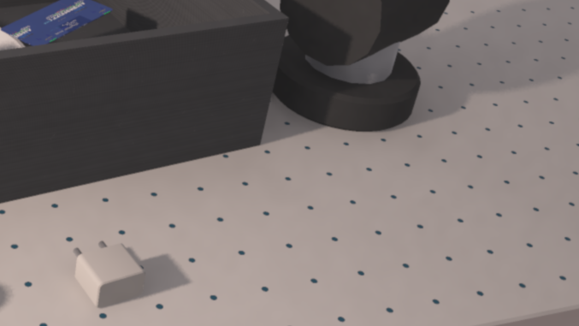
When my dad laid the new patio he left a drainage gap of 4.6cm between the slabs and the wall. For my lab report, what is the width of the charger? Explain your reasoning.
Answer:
Depth ~ 62.4 cm
Endpoints: (78, 280), (137, 262)
Apparent size = sqrt((137 - 78)**2 + (280 - 262)**2) = 62 px
Focal length ~ 960 px
True size = depth * apparent size / focal length = 62.4 * 62 / 960 = 4.0 cm
